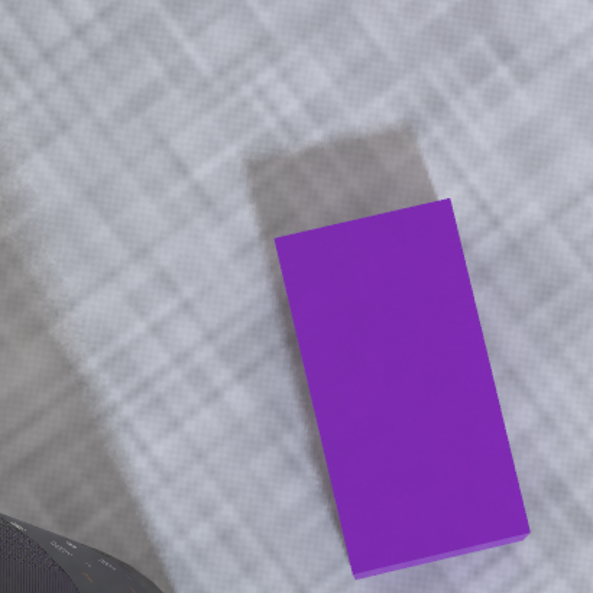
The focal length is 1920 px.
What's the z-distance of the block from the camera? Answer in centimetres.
Approximately 46.2 centimeters
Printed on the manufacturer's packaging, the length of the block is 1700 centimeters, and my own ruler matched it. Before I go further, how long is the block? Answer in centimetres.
1700 centimeters can't be right. It looks like about 8.5 centimeters.
